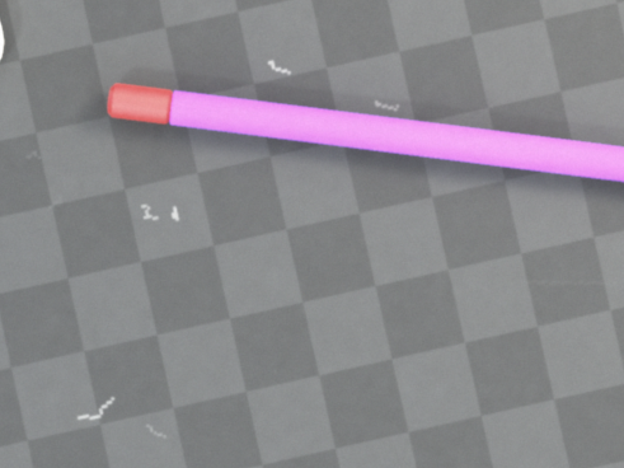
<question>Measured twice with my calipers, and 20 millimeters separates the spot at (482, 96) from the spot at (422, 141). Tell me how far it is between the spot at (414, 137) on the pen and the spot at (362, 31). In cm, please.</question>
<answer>2.9 centimeters.</answer>
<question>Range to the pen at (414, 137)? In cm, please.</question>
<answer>57.5 centimeters.</answer>
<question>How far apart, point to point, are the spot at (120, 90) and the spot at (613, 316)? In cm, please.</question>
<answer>12.8 centimeters.</answer>
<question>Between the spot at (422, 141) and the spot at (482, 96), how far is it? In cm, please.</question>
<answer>2 centimeters.</answer>
